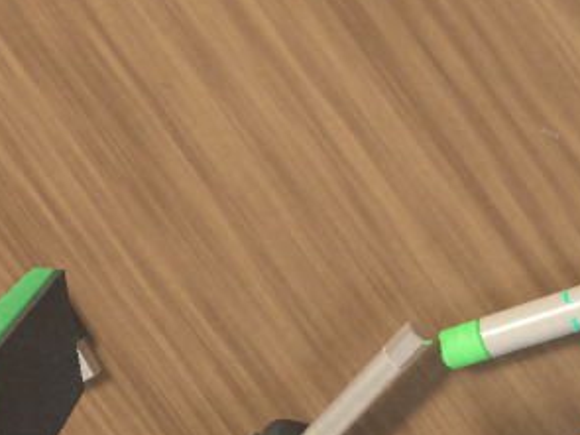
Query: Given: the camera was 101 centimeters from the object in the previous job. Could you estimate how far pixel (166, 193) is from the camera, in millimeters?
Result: That's 223 millimeters.
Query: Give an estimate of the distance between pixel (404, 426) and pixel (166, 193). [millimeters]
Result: roughly 94 millimeters
